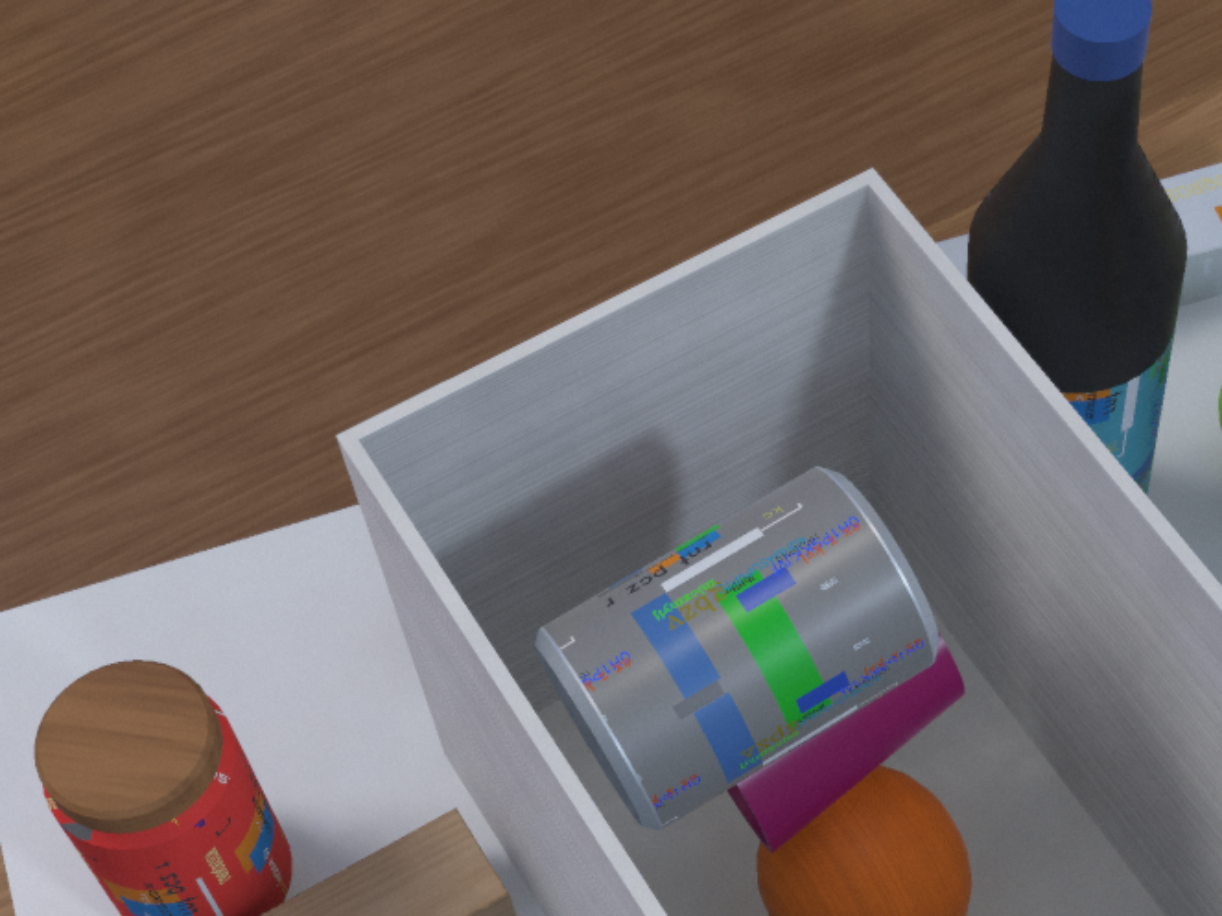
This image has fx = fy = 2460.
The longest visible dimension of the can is 11.2cm.
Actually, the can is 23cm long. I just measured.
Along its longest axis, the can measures 23cm.
